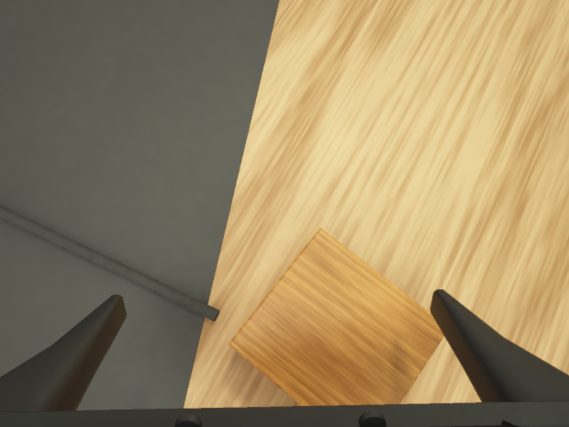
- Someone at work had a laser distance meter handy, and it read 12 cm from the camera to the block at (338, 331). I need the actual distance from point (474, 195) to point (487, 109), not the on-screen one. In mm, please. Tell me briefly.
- The straight-line distance between point (474, 195) and point (487, 109) is 47 mm.
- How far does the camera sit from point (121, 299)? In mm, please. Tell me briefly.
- Seen from the camera, point (121, 299) lies at a depth of 94 mm.
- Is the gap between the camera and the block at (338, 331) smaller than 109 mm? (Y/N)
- N
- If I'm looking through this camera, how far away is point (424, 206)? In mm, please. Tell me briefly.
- The camera is separated from point (424, 206) by 178 mm.
